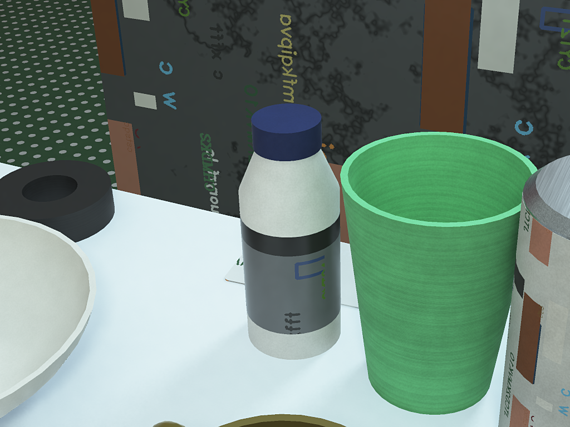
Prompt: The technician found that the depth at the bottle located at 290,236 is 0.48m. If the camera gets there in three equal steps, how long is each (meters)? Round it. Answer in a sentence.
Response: Going by the figure you gave, it's 0.16m.

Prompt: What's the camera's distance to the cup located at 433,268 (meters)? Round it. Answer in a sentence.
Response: That's 0.42m.

